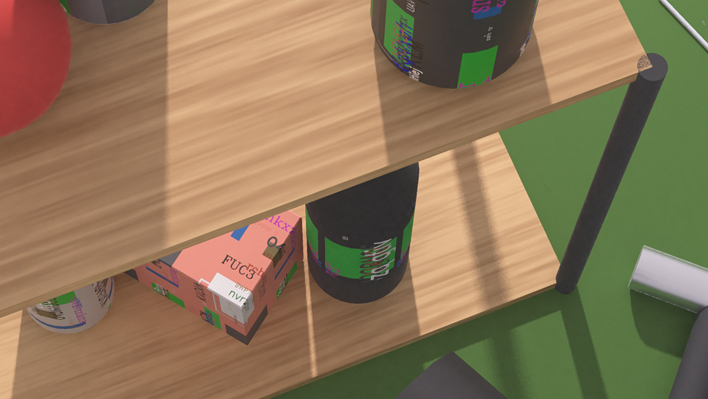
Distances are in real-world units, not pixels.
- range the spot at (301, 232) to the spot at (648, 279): 20.6cm.
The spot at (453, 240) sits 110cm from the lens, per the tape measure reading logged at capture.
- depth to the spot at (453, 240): 110cm.
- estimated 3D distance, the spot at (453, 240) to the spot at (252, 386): 15.4cm.
